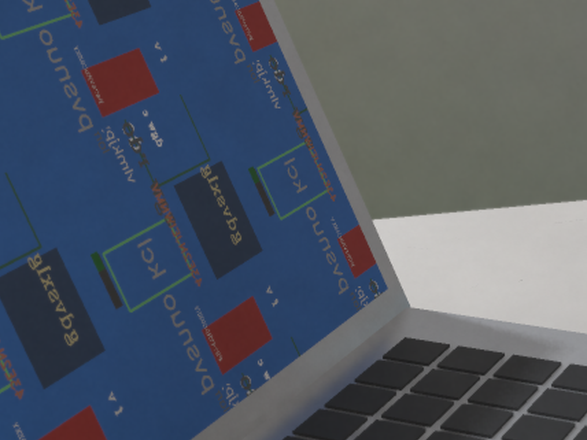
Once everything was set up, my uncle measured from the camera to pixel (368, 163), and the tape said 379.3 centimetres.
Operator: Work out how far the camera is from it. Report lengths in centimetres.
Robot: Seen from the camera, pixel (368, 163) lies at a depth of 379.3 centimetres.
